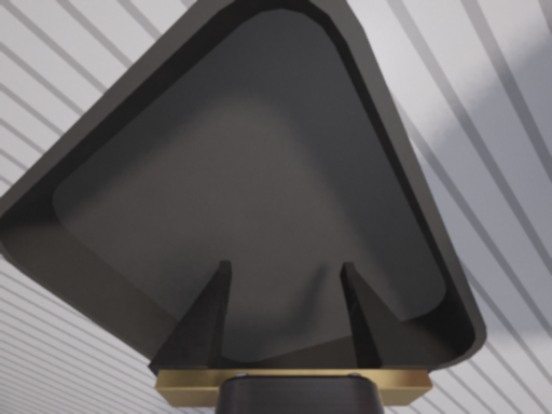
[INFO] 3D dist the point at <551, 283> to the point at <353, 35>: 18.9 cm
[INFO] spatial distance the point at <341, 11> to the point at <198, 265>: 15 cm
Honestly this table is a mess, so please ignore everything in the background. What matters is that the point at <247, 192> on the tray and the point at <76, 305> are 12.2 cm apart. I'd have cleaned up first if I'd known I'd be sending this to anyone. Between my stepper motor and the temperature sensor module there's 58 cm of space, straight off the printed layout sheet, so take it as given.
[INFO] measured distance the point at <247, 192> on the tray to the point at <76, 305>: 12.2 cm
